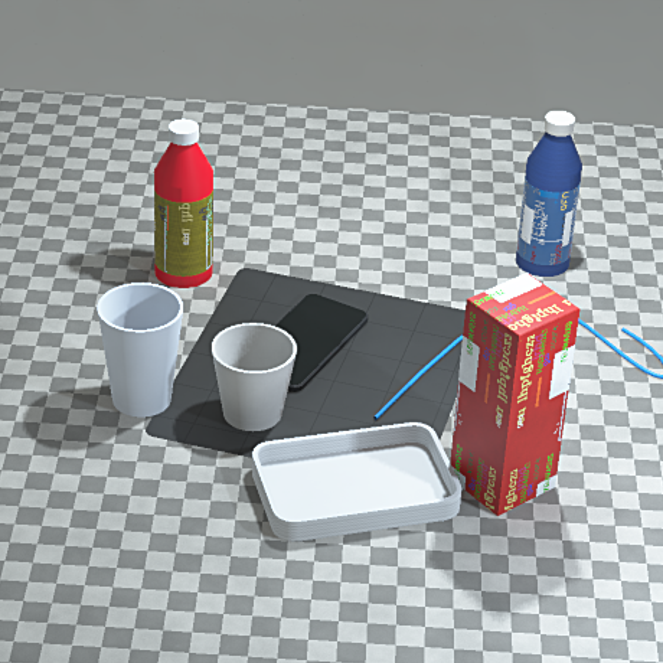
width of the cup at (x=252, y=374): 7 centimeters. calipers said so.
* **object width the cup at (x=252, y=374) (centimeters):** 7
